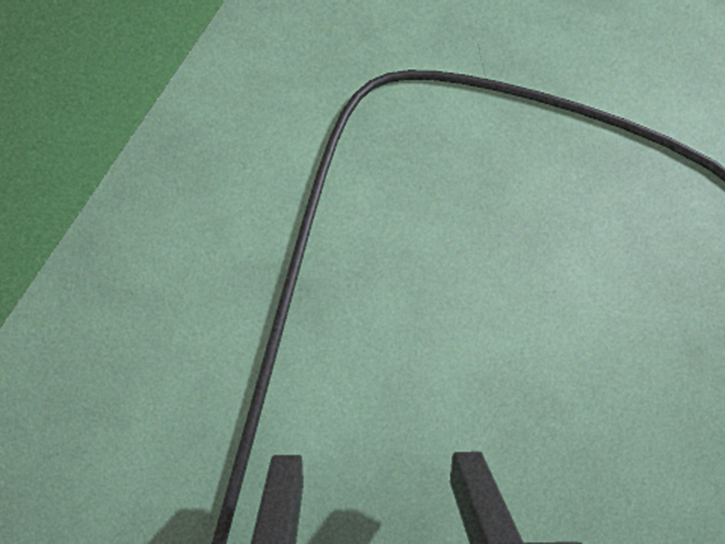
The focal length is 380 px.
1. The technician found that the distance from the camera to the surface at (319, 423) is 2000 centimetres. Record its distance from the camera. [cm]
2000 centimetres can't be right. It looks like about 15.1 centimetres.
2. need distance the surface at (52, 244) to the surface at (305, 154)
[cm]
130.9 centimetres
